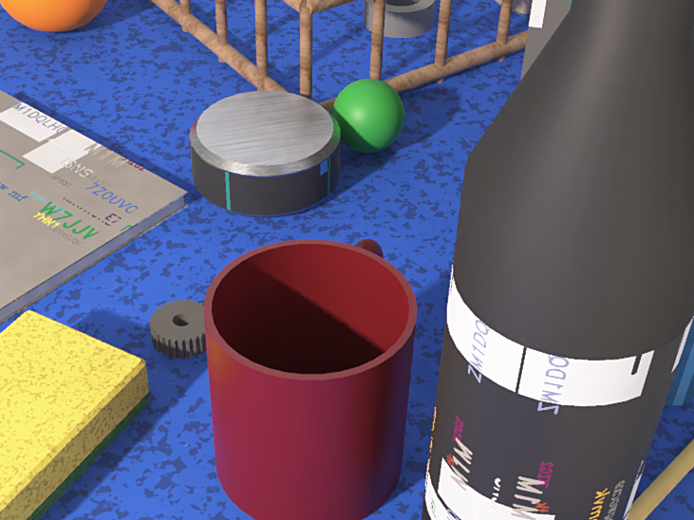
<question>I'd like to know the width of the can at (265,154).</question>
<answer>8.2 centimeters.</answer>
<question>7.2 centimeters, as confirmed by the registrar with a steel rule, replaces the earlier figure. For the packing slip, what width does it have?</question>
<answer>7.2 centimeters.</answer>
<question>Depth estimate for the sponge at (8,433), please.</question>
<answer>41.4 centimeters.</answer>
